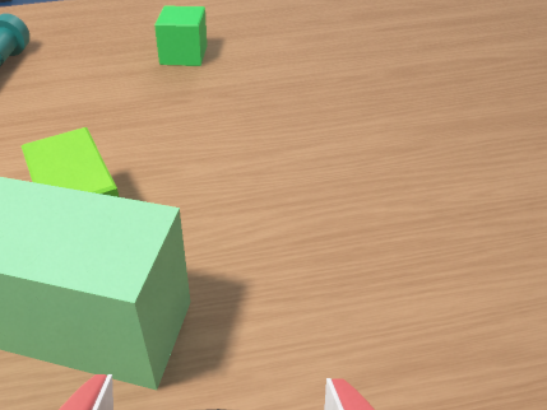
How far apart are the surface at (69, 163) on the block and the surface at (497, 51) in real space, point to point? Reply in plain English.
It's about 355 mm.

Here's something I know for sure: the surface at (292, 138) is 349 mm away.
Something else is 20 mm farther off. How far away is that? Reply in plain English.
That comes to 369 mm.

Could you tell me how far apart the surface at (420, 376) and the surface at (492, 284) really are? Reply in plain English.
It comes to 70 mm.

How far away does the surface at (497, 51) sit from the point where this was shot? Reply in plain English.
Depth: 446 mm.

